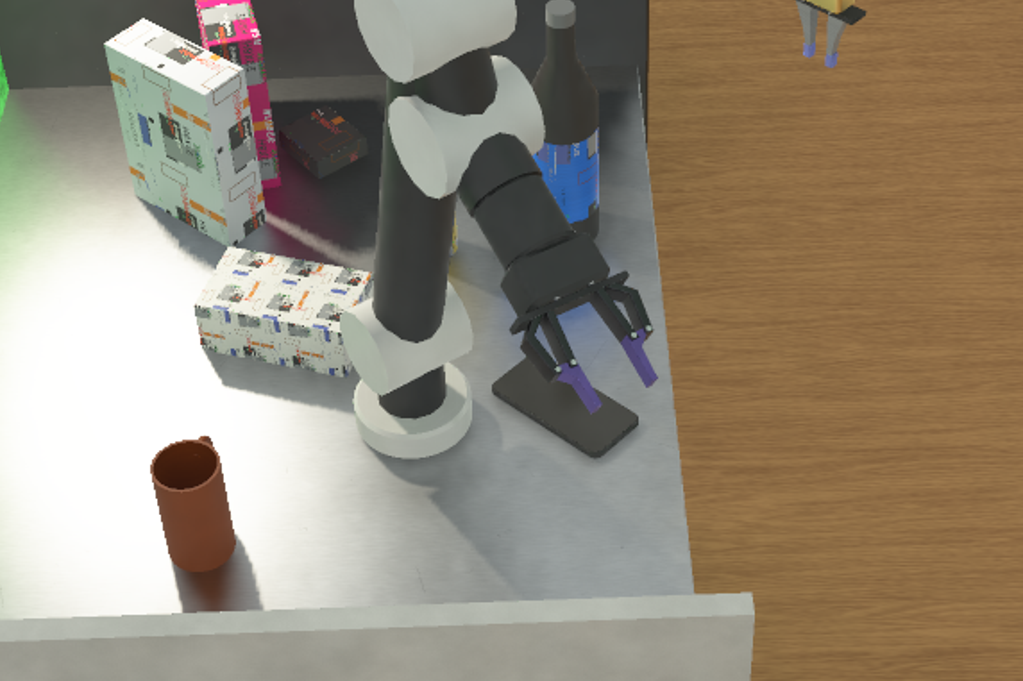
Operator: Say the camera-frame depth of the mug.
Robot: Close to 1.91 m.
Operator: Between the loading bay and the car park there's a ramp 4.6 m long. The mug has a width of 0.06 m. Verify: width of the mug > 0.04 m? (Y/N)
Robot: Y
